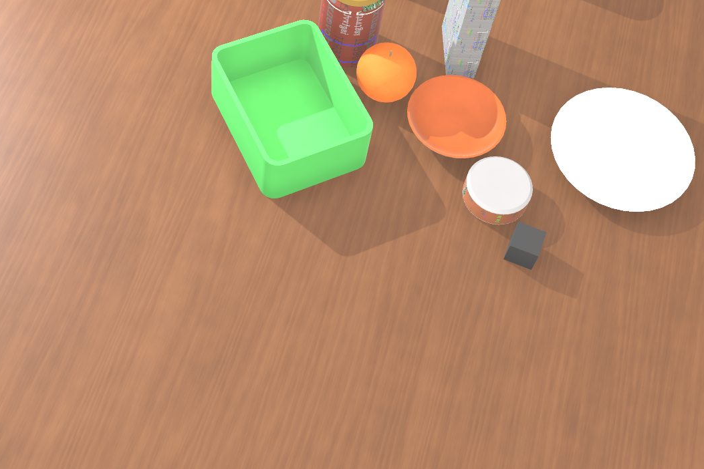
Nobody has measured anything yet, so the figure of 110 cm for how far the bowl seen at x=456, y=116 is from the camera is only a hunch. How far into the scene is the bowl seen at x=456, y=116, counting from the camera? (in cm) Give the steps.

Real span: about 12.9 cm
Opposite edges: (408, 116), (505, 116)
Span in the image = 505 - 408 = 97 px
Focal length: about 1150 px
Depth = focal length * real span / span in the image = 1150 * 12.9 / 97 = 152.9 cm
